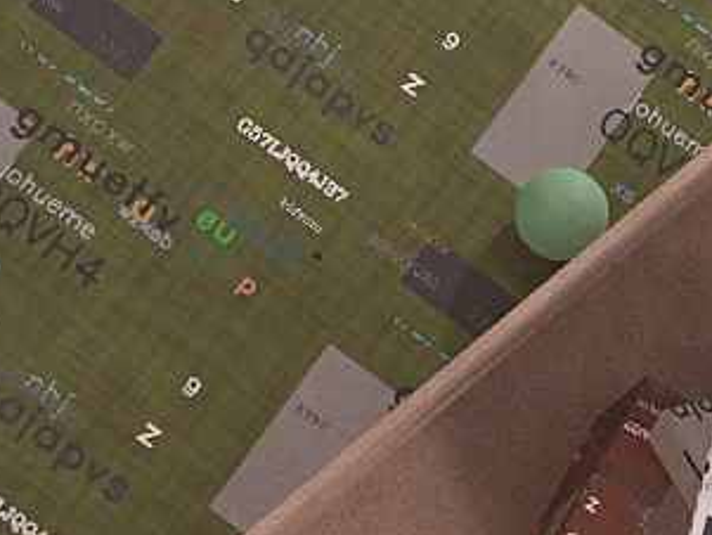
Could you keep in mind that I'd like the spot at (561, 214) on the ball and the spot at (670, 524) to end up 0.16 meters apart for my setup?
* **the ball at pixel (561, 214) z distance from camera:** 1.27 meters
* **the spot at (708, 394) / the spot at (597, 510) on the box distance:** 0.12 meters
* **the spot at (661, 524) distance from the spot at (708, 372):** 0.07 meters
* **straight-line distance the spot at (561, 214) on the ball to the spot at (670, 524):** 0.14 meters
